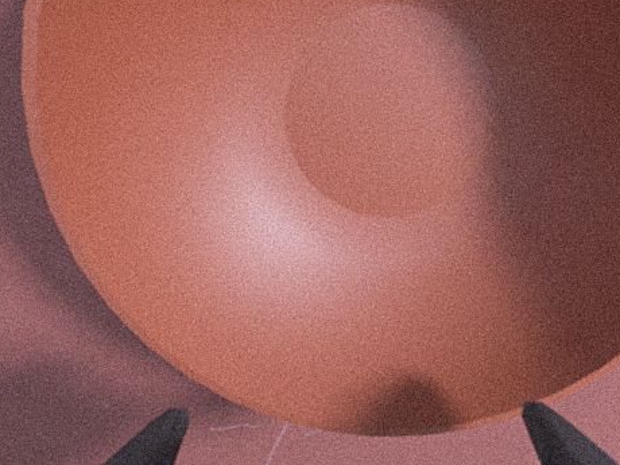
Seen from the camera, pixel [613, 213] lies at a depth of 14.5 cm.
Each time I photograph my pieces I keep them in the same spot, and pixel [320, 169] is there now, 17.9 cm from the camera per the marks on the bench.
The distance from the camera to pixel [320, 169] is 17.9 cm.
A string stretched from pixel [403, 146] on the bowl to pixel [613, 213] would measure 7.1 cm.
